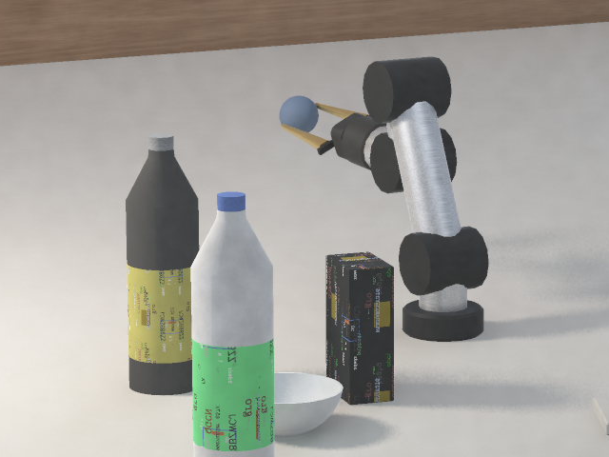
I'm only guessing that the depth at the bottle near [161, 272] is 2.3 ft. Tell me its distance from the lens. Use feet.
10.1 ft
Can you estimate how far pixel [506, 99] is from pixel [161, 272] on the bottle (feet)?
7.6 ft
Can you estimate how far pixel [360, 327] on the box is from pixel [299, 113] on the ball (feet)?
2.3 ft
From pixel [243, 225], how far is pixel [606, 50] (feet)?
11.1 ft
